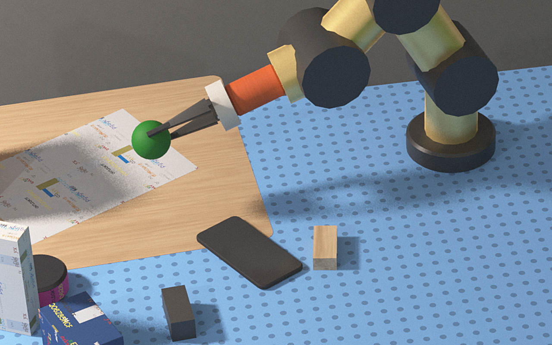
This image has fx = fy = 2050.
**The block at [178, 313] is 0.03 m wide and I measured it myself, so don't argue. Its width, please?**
0.03 m.

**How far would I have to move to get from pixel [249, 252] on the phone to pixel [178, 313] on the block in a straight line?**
About 0.15 m.

